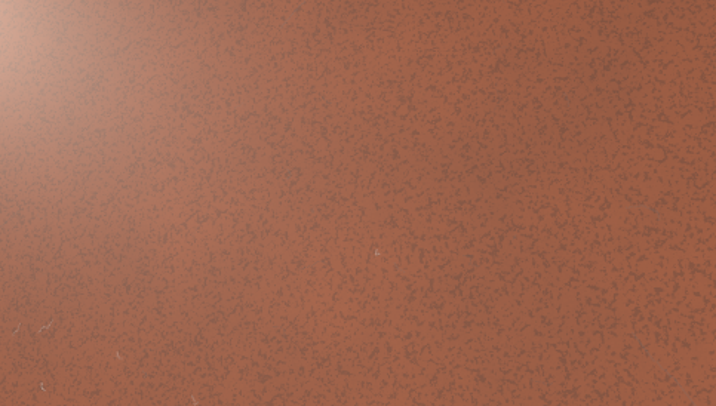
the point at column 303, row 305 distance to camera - 23 centimeters.
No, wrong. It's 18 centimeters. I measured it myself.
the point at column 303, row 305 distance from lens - 18 centimeters.
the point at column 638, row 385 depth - 14.8 centimeters.
